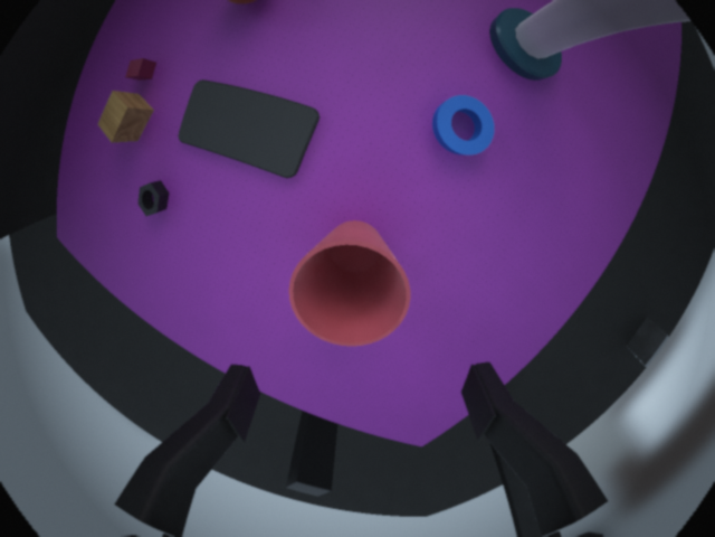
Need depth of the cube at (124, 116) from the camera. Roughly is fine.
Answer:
17 cm.
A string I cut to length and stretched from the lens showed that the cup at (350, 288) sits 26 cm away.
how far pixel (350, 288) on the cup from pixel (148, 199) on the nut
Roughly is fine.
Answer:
29 cm.
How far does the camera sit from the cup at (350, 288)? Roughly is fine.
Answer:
26 cm.
